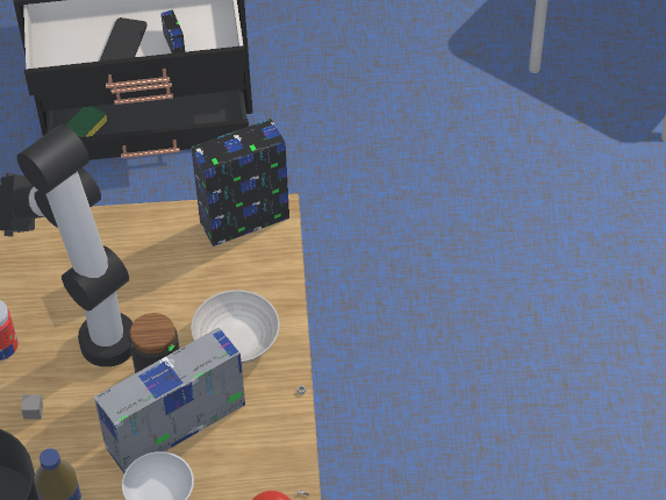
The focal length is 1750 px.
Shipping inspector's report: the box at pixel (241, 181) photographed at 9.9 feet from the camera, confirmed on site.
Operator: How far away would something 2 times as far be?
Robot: 19.8 feet
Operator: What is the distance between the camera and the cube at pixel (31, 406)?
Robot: ~9.5 feet
